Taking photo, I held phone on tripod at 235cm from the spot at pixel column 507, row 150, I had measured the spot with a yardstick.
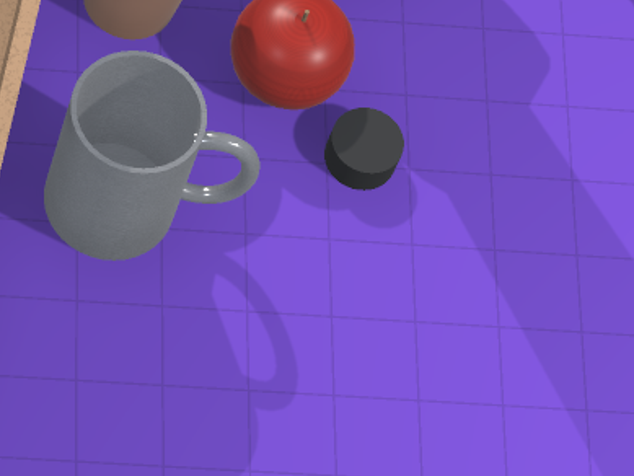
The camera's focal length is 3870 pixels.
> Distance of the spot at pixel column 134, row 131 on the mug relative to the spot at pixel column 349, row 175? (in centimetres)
13
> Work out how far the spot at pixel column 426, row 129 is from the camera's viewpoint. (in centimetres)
235
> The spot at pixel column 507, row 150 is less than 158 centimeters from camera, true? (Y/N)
N
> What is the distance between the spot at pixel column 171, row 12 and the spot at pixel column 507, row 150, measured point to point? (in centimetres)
22
